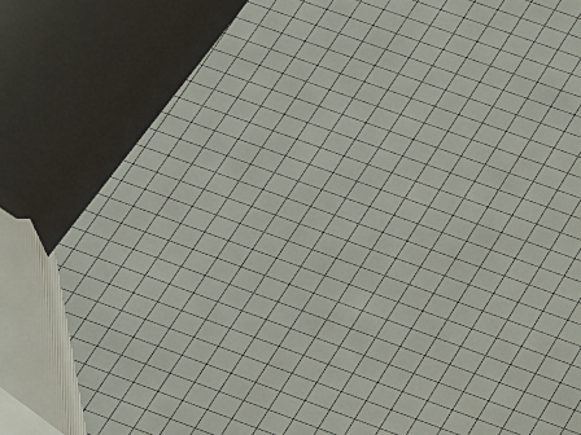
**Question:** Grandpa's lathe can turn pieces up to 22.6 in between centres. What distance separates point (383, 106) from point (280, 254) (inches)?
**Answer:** 3.7 in.

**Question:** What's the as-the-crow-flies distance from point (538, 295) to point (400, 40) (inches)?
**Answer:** 5.9 in.

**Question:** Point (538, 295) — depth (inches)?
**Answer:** 80.2 in.

